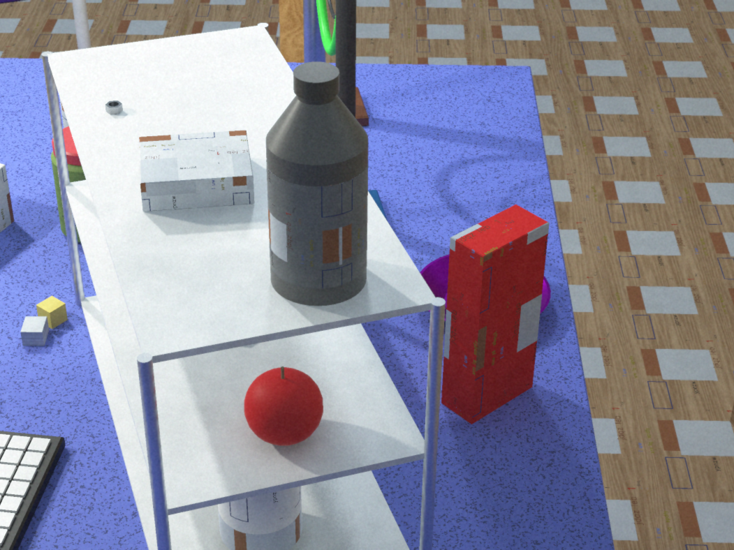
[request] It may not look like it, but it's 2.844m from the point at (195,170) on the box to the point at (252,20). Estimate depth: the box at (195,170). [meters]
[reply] The camera is 0.923m from the box at (195,170).
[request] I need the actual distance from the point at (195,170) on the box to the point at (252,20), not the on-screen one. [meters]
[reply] 2.844m
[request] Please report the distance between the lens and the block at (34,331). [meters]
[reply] 1.199m from the camera.
